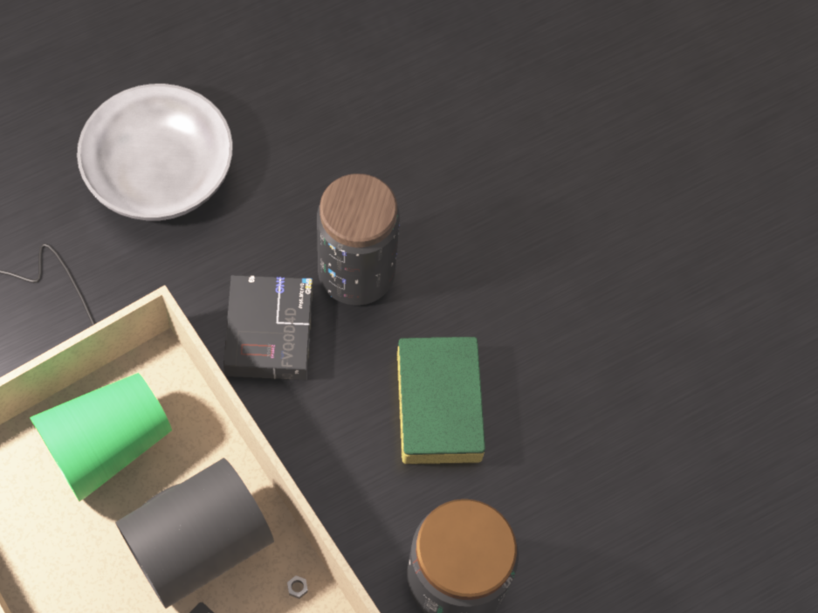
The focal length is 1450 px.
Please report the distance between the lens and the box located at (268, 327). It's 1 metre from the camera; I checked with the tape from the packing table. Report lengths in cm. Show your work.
Depth ≈ 100.0 cm (from the question)
There's nothing to calculate: the depth is 100.0 cm.
